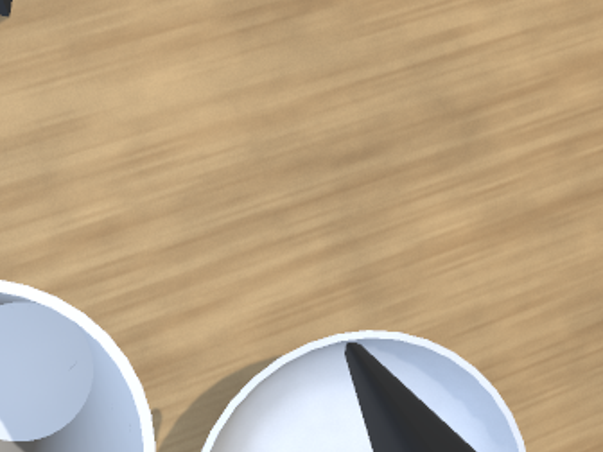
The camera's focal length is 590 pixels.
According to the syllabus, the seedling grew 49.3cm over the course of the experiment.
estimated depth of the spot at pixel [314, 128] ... 27.3cm
